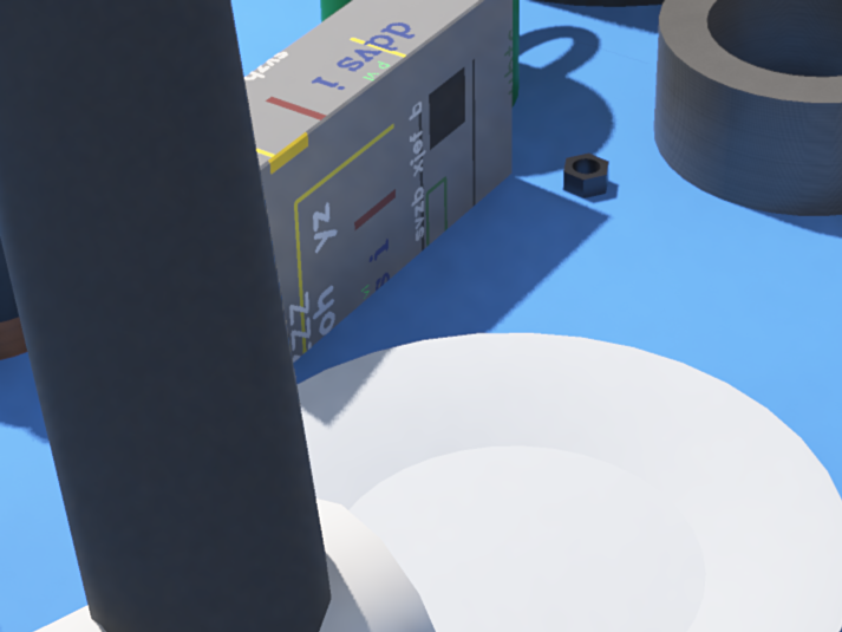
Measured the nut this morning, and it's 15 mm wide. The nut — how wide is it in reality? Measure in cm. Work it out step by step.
Real span ≈ 1.5 cm (from the question)
There's nothing to calculate: the width is 1.5 cm.
